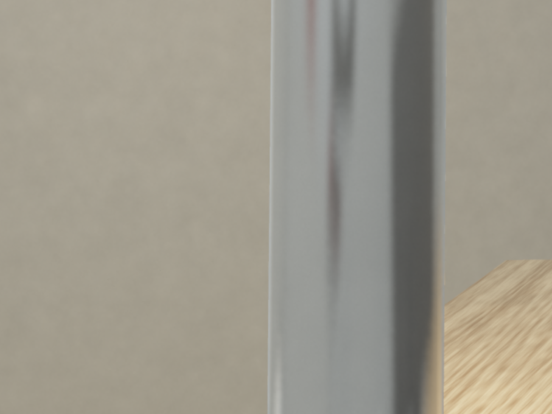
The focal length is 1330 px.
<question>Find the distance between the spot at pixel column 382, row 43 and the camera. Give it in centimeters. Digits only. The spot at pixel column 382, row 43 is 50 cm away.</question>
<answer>50</answer>
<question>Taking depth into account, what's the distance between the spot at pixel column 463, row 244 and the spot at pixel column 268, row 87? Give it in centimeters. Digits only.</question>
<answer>52.2</answer>
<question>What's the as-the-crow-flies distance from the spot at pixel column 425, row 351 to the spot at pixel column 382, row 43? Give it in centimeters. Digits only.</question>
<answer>11.8</answer>
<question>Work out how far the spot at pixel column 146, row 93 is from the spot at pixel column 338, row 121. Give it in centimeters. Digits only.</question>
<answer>211.8</answer>
